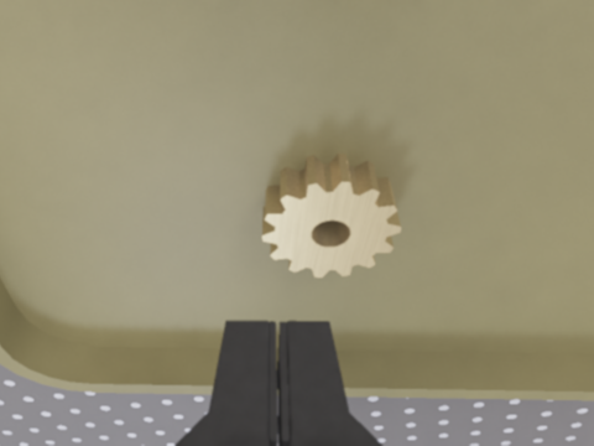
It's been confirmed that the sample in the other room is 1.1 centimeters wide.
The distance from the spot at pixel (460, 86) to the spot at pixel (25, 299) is 18 centimeters.
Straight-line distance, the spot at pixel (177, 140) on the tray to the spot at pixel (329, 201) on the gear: 4.9 centimeters.
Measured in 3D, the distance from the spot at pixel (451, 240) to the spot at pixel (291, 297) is 6.5 centimeters.
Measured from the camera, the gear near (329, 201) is 15.4 centimeters away.
